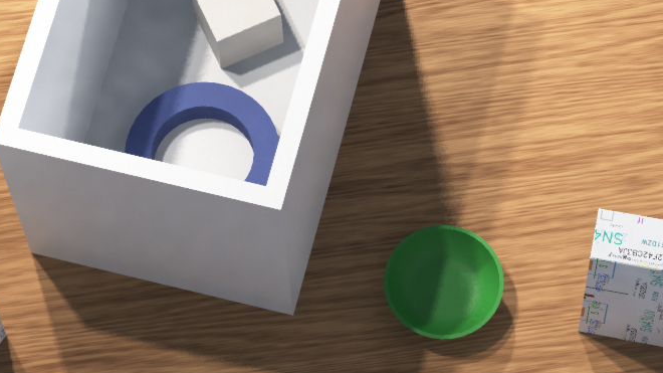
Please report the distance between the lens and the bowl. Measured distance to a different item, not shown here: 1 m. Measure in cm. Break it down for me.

True size ≈ 8.6 cm
Endpoints: (384, 282), (502, 282)
Size in the image = 502 − 384 = 118 px
Focal length ≈ 2930 px
Depth = focal length × true size ÷ size in the image = 2930 × 8.6 ÷ 118 = 213.5 cm
